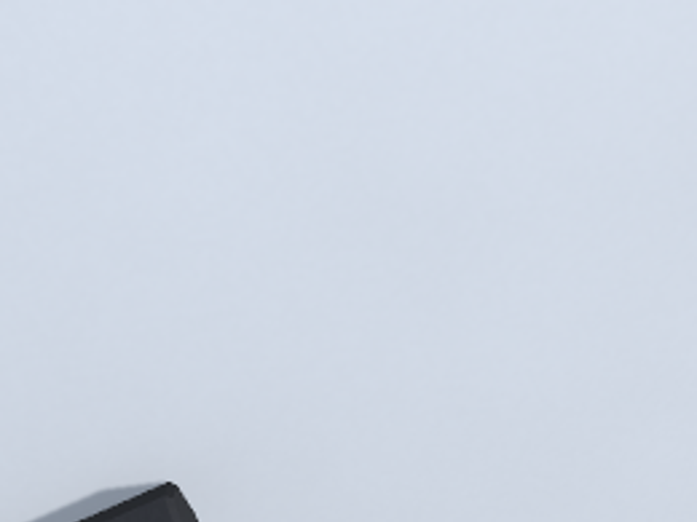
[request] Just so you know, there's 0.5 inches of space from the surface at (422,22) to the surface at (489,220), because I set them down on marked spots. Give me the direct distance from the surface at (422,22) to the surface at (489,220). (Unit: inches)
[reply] I get 0.5 inches.
